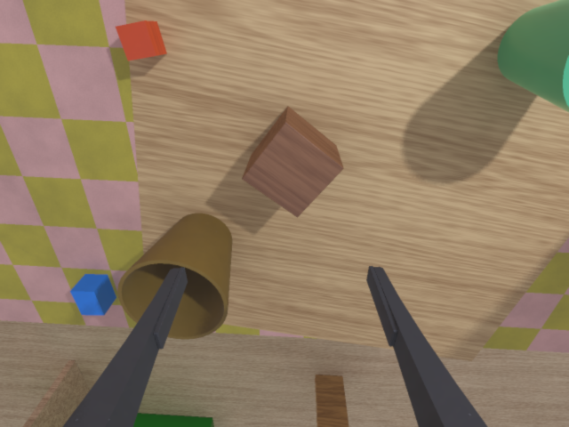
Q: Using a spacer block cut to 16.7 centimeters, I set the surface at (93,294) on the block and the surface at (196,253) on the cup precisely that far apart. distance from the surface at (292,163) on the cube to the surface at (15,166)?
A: 26.2 centimeters
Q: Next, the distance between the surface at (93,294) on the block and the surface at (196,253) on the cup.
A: 16.7 centimeters
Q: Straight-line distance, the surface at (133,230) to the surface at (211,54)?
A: 18.8 centimeters
